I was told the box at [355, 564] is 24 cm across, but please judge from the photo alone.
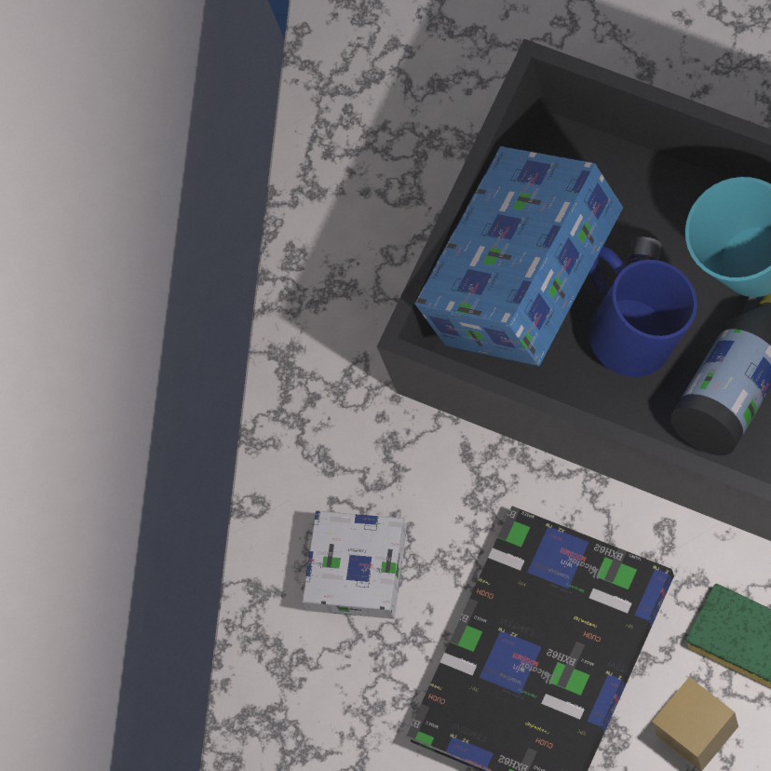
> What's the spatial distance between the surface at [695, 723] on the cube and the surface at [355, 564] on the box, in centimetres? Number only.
32
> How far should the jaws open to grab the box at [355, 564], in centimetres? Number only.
8
